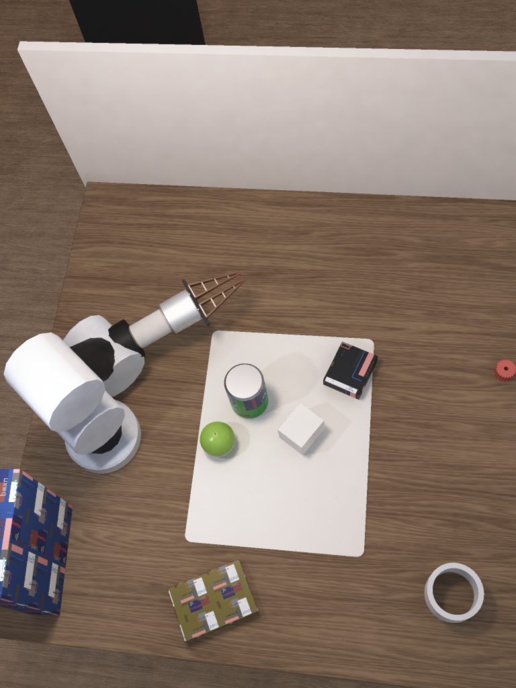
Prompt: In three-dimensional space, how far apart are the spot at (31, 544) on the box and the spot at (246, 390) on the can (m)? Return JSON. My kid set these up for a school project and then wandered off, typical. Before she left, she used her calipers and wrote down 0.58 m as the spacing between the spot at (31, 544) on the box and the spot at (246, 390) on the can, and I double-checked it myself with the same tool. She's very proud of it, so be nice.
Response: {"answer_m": 0.58}

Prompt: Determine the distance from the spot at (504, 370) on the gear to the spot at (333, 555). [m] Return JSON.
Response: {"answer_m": 0.61}

